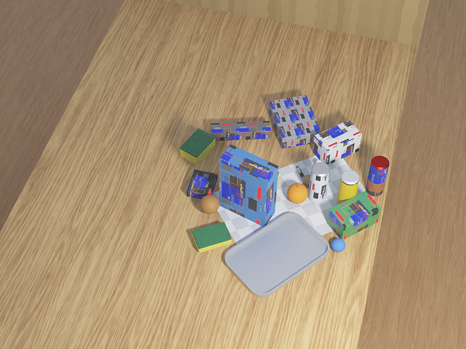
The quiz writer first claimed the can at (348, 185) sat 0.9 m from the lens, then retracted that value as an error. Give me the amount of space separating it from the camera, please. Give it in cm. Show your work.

True size ≈ 5.2 cm
Endpoints: (339, 186), (357, 189)
Size in pixels = sqrt((357 - 339)^2 + (189 - 186)^2) = 18 px
Focal length ≈ 860 px
Distance from the camera = focal length * true size / size in pixels = 860 * 5.2 / 18 = 248.4 cm
